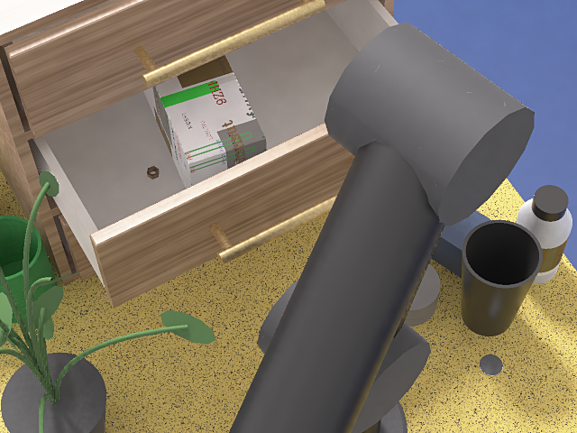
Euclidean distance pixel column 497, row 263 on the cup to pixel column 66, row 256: 40 centimetres.
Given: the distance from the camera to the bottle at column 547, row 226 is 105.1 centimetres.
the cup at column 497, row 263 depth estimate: 107.7 centimetres.
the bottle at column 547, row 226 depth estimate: 105.1 centimetres.
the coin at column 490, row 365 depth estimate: 107.2 centimetres.
